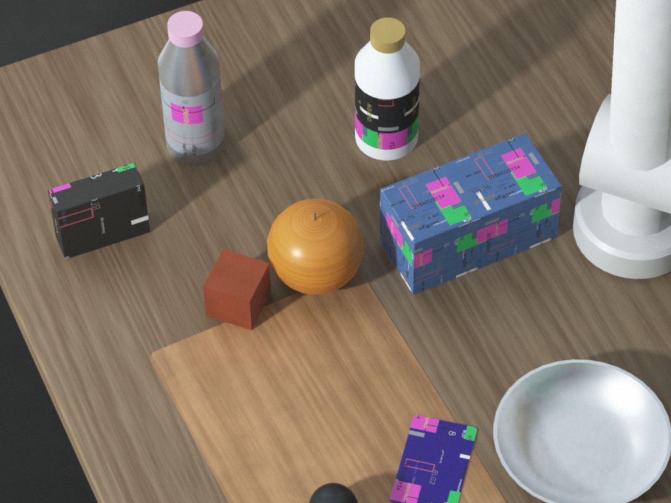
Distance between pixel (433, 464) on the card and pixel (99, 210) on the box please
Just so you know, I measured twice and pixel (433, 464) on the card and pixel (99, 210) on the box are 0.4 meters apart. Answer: 0.4 meters
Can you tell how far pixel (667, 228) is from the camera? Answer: 2.26 meters
